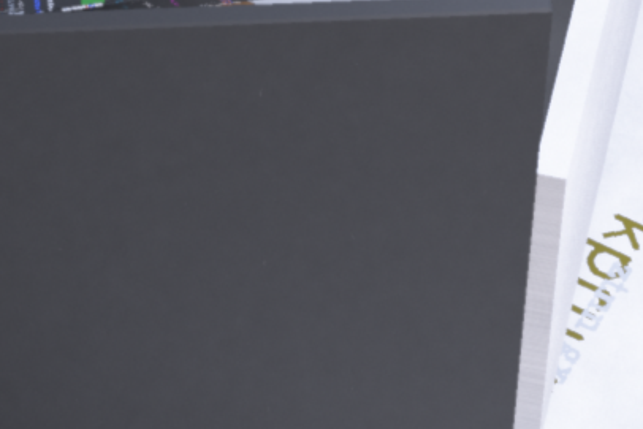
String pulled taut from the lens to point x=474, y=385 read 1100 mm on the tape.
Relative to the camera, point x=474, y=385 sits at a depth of 1100 mm.
